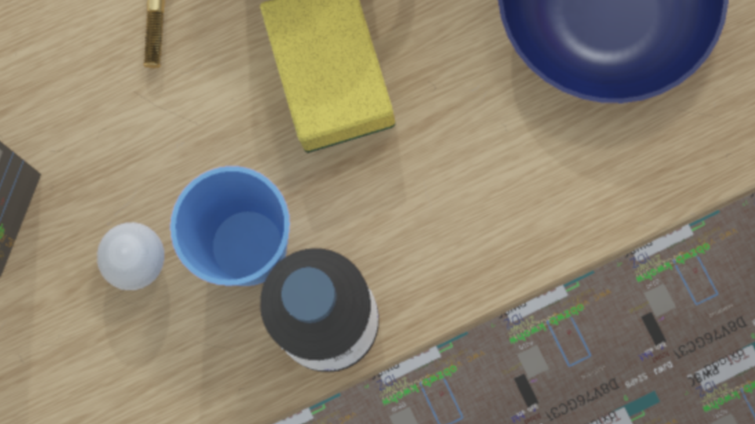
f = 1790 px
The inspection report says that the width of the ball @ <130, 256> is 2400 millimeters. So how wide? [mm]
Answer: I think there's been a mix-up: it looks like 41 millimeters, not 2400 millimeters.
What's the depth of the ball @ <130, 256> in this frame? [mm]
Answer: 1122 millimeters
